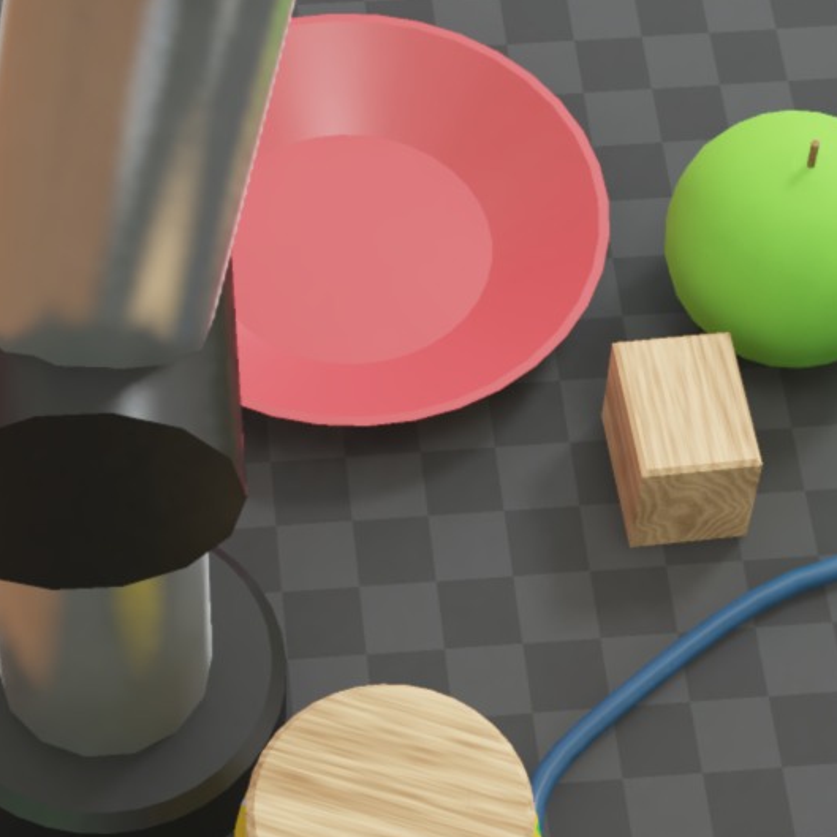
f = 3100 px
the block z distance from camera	87 centimetres.
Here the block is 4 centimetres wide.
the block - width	4 centimetres.
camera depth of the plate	91 centimetres.
